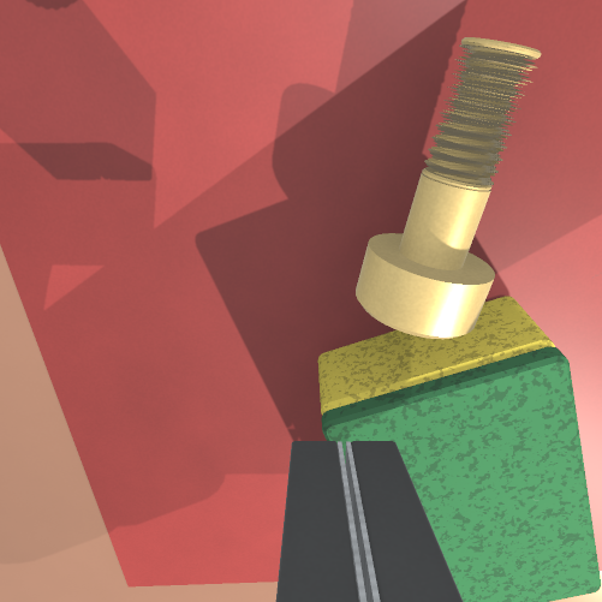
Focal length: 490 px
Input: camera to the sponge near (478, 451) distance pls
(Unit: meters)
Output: around 0.122 metres
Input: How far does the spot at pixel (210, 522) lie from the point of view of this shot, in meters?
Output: around 0.182 metres
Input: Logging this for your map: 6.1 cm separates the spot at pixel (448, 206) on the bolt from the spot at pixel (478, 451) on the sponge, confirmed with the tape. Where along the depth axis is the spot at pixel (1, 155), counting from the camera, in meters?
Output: around 0.122 metres
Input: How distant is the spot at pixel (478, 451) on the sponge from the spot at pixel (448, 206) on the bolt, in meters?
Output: 0.061 metres
